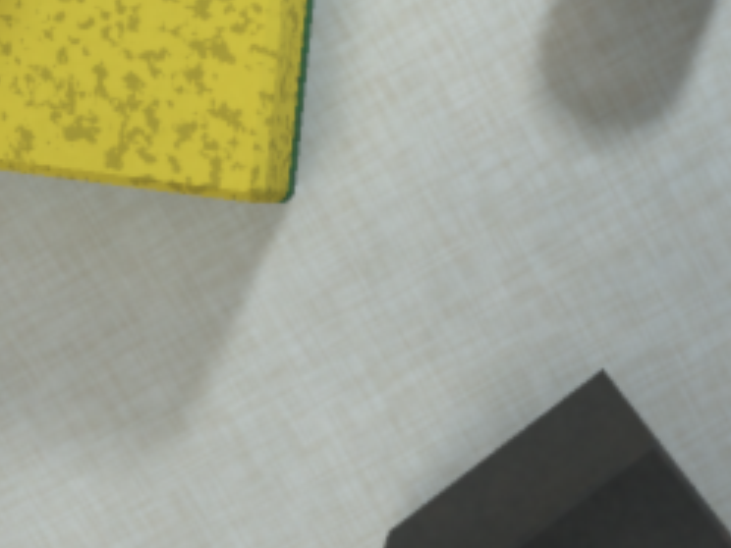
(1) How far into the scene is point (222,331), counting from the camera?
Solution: Its depth is about 19.3 cm.
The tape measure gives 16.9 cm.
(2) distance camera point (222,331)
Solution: 16.9 cm.
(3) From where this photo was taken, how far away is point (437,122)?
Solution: 16 cm.
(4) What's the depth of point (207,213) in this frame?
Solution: That's 16.8 cm.
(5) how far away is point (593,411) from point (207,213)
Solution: It comes to 8.1 cm.
